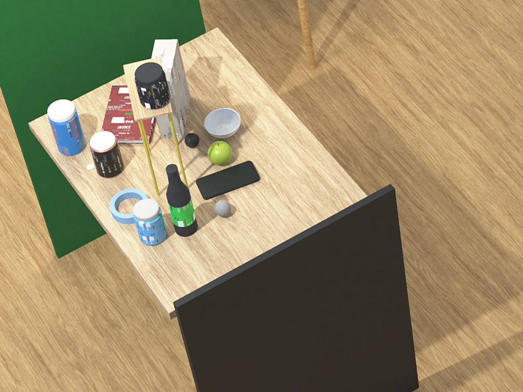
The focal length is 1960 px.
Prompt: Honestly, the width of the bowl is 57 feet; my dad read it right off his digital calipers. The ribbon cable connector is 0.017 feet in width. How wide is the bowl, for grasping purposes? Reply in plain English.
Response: I think there's been a mix-up: it looks like 0.3 feet, not 57 feet.

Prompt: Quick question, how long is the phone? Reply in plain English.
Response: It's about 0.5 feet long.

